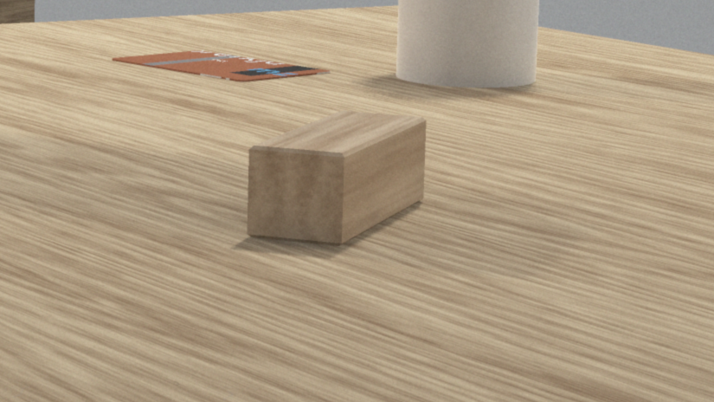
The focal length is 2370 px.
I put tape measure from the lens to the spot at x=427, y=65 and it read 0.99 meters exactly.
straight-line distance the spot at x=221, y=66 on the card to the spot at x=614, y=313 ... 0.461 meters
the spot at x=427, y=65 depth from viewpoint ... 0.99 meters
